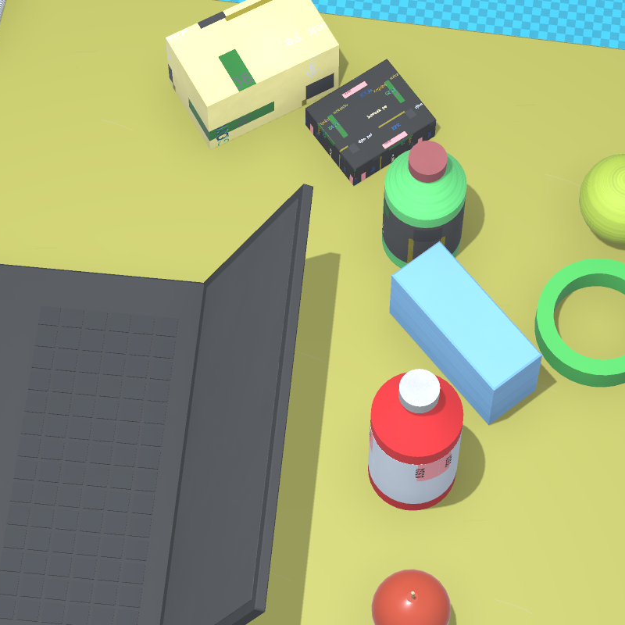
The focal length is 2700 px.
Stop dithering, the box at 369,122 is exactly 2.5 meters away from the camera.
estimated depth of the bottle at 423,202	2.4 meters
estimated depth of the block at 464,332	2.4 meters
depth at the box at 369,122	2.5 meters
